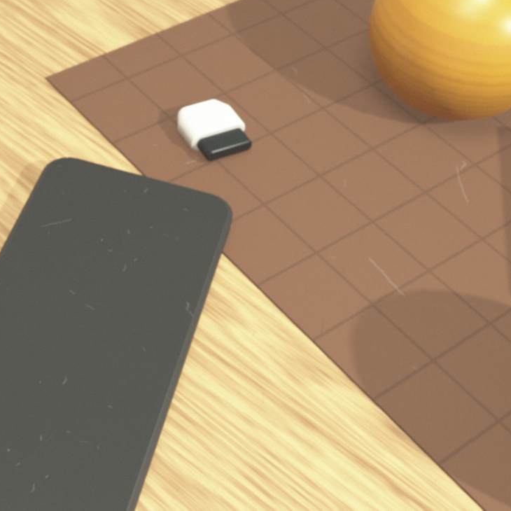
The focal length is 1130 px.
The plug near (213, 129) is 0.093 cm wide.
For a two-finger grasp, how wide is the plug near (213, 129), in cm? That 0.093 cm doesn't fit this picture. I'd estimate 2.6 cm.
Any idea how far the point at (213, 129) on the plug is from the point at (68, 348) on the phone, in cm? 12.7 cm
